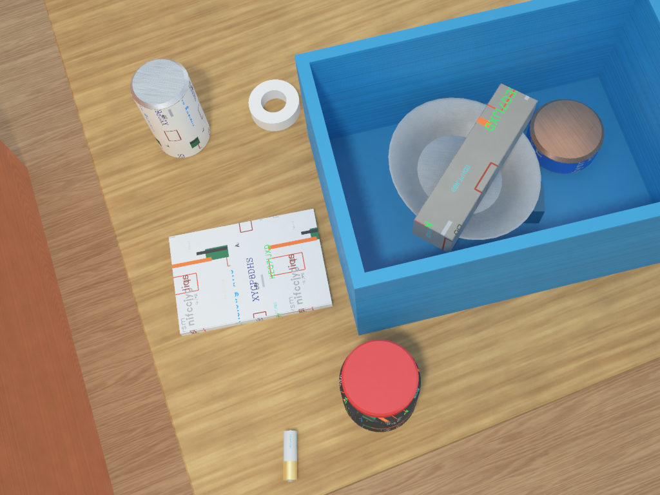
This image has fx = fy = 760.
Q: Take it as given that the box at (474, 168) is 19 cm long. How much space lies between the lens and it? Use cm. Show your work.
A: Physical span ≈ 19.0 cm (your figure)
Edge pixels: (428, 242), (519, 92)
Span in pixels = √((519 - 428)² + (242 - 92)²) = 175 px
Depth = focal length · physical span / span in pixels = 760 · 19.0 / 175 = 82.5 cm
